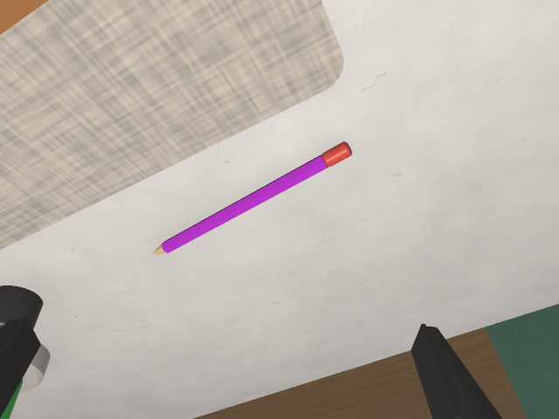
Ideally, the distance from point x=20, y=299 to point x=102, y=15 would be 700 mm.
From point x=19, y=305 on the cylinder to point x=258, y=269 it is 164 mm.
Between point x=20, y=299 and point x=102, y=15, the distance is 212 mm.
